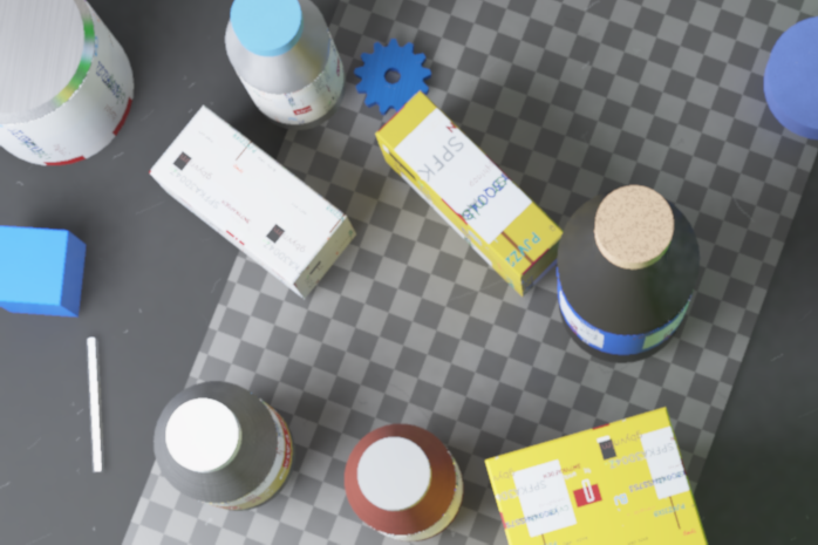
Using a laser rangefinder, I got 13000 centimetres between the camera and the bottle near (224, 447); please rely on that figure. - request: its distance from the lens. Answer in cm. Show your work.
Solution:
13000 centimetres can't be right, so I'll go by the picture.
Actual size ≈ 5.1 cm
Opposite edges: (198, 500), (251, 393)
Apparent size = √((251 − 198)² + (500 − 393)²) = 119 px
Focal length ≈ 2550 px
Depth = focal length × actual size / apparent size = 2550 × 5.1 / 119 = 109.3 cm
